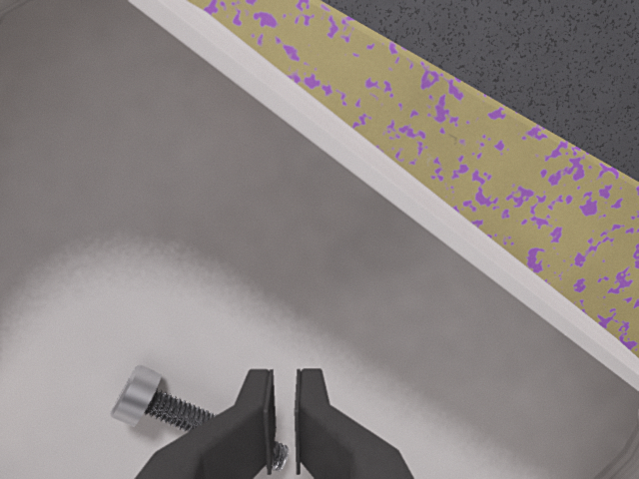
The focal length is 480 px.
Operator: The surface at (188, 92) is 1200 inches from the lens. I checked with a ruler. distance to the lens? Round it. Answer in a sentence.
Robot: It looks closer to 6 inches, so I'd double-check that 1200 inches.
